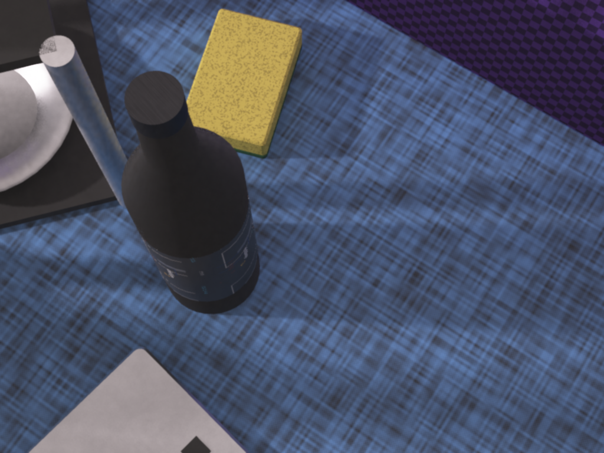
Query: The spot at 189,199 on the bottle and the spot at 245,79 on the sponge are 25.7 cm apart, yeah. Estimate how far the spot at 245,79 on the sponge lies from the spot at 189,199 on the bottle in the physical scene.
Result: 25.7 cm.
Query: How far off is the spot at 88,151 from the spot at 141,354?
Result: 17.7 cm.
